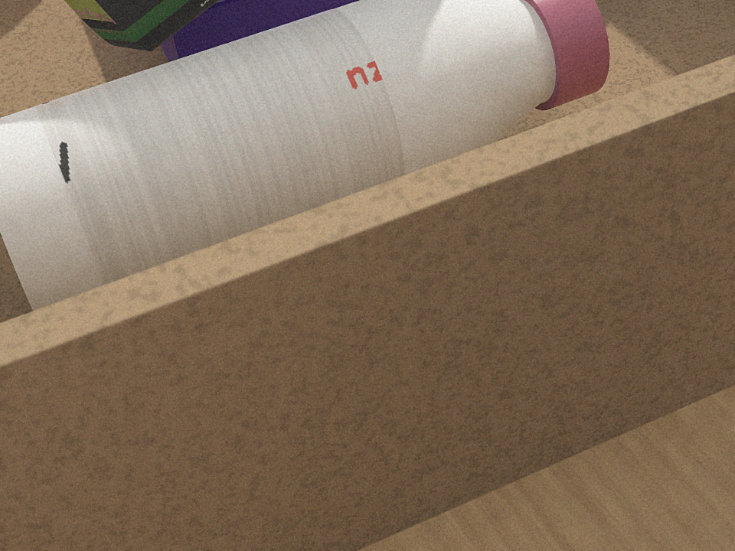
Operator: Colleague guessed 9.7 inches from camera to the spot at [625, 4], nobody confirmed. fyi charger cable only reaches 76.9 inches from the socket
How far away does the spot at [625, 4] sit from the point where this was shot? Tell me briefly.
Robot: It's about 12.4 inches away.
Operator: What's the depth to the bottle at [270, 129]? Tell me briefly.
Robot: It's roughly 8.8 inches from the lens.
